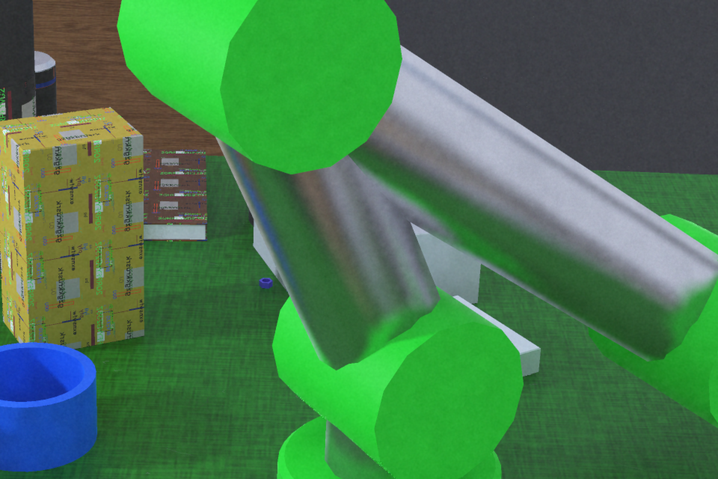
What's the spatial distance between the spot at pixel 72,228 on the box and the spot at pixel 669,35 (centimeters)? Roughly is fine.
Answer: 336 cm
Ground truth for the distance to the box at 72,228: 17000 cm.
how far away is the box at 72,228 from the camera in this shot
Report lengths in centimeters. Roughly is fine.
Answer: It looks closer to 124 cm, so I'd double-check that 17000 cm.
